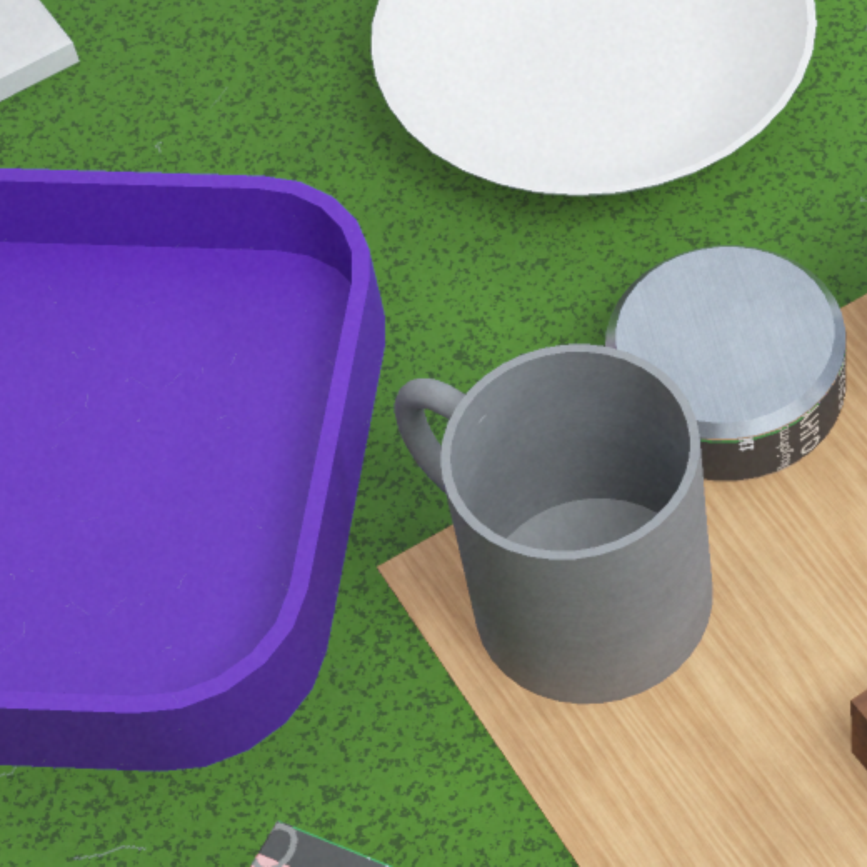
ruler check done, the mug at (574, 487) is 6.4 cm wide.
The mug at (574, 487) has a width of 6.4 cm.
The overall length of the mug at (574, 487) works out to 9.8 cm.
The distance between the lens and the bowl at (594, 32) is 86.5 cm.
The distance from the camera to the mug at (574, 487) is 74.3 cm.
